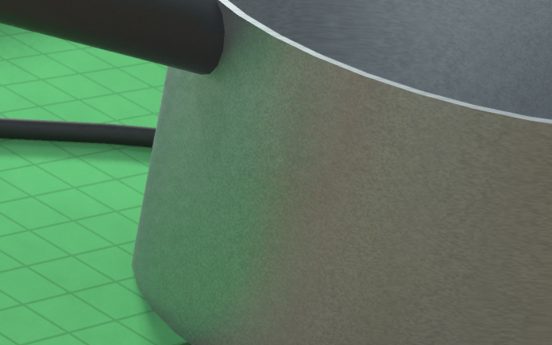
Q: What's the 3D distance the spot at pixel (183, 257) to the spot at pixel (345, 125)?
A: 7.4 cm
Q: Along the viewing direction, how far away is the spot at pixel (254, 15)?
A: 79.8 cm
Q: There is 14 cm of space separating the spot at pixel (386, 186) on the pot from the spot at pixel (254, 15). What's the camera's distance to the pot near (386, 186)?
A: 67.4 cm
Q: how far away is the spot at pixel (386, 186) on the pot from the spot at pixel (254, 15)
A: 14 cm
